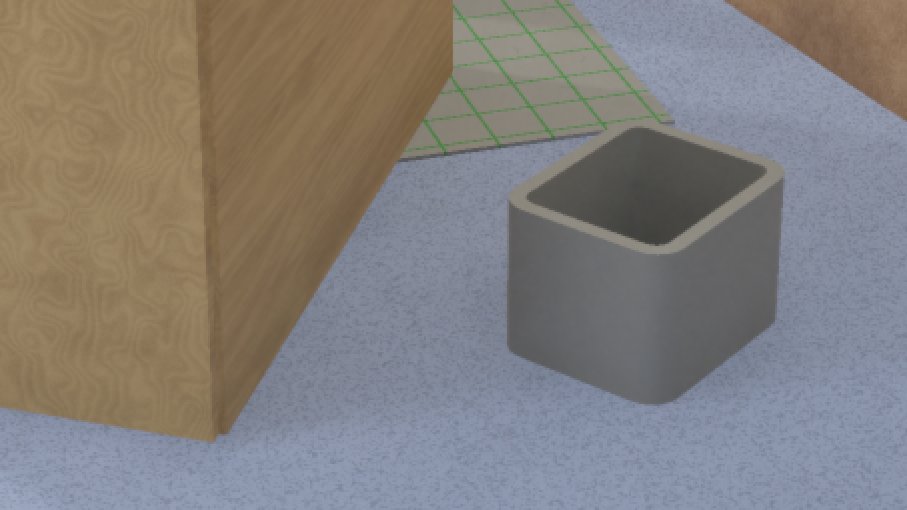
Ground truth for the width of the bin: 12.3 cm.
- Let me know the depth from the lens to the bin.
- 114.3 cm
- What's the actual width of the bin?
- 12.3 cm
